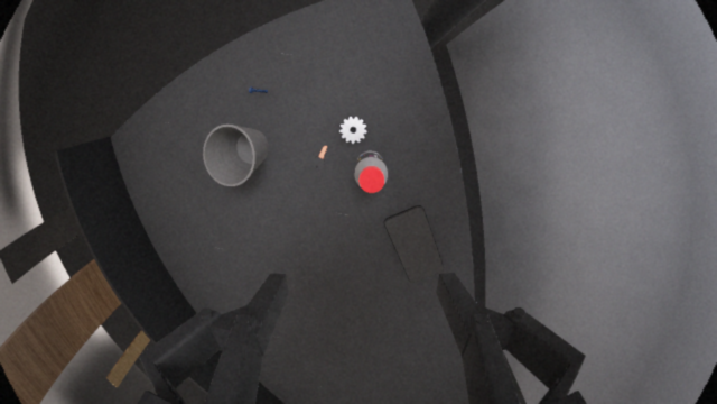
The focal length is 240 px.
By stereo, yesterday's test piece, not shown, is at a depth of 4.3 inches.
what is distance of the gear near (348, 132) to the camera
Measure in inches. 13.5 inches.
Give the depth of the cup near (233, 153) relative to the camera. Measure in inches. 14 inches.
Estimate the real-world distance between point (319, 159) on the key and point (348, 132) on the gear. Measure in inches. 2.5 inches.
